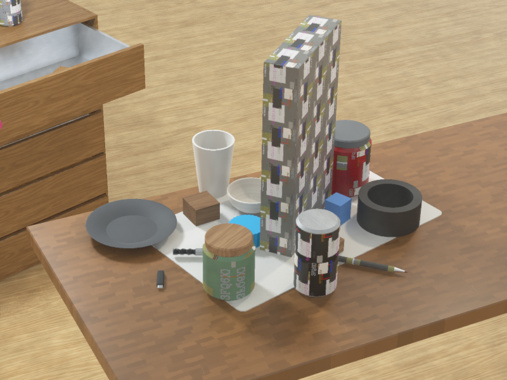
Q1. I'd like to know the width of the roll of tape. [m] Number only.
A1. 0.1

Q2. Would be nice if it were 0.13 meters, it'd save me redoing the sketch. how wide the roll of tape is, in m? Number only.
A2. 0.1

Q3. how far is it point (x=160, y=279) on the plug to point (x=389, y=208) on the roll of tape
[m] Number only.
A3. 0.39

